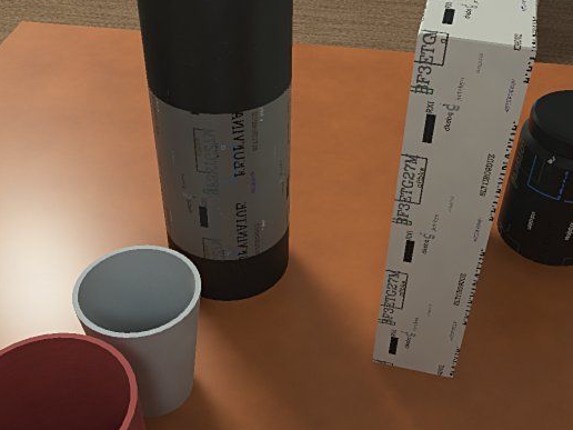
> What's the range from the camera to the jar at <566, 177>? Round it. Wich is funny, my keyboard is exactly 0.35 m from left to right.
roughly 0.49 m
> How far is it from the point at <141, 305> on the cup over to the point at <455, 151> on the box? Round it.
roughly 0.22 m
